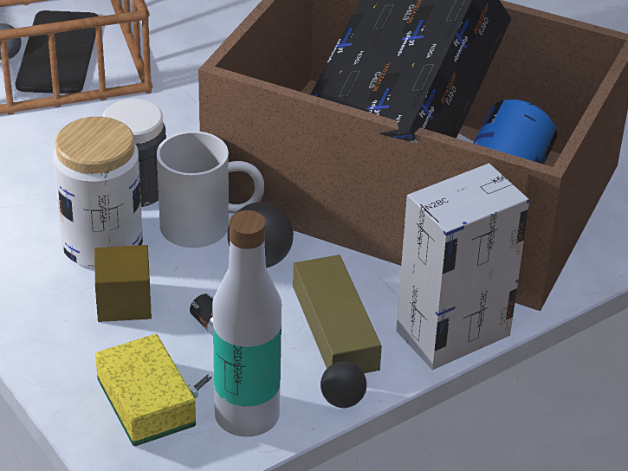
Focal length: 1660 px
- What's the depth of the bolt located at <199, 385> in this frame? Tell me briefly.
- Close to 1.5 m.
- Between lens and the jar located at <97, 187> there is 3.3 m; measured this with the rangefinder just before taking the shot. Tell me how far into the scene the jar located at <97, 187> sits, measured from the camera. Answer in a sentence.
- The depth is 3.3 m.
